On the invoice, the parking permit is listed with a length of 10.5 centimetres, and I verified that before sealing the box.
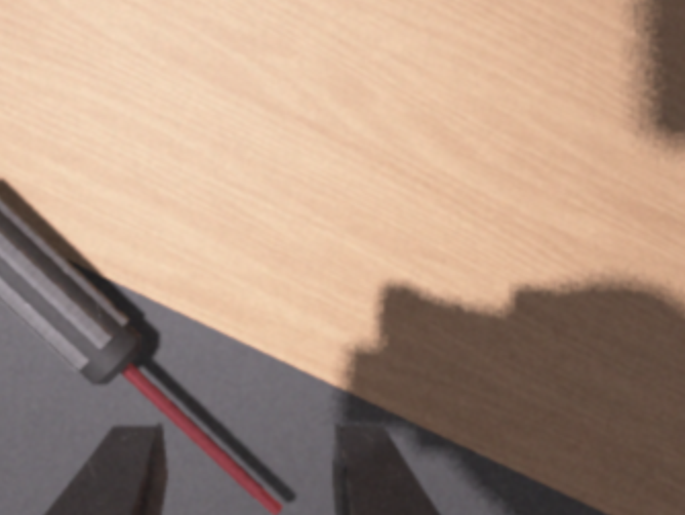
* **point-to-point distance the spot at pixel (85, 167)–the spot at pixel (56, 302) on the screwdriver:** 4.6 centimetres.
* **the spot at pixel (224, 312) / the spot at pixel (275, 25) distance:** 9.4 centimetres.
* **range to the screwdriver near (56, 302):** 22.6 centimetres.
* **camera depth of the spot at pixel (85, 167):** 23.9 centimetres.
